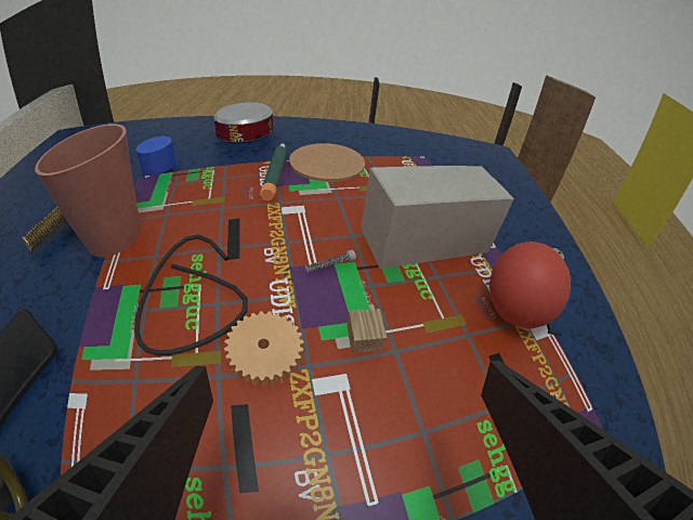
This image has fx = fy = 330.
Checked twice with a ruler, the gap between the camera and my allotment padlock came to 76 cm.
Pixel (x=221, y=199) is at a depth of 32 cm.
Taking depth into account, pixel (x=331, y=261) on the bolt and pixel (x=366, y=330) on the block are 7 cm apart.
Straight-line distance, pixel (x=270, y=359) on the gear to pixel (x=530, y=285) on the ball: 18 cm.
